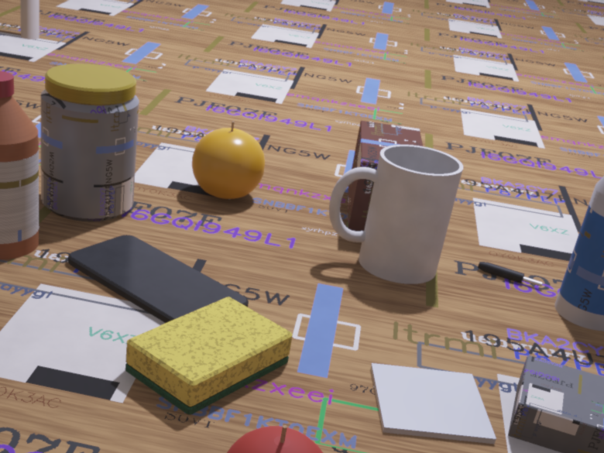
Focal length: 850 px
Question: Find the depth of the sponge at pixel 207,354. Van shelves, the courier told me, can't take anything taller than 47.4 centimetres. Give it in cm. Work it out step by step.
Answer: True size: about 10.8 cm
Opposite edges: (143, 383), (279, 325)
Size in the image = sqrt((279 - 143)^2 + (383 - 325)^2) = 148 px
Depth = focal length * true size / size in the image = 850 * 10.8 / 148 = 62.0 cm
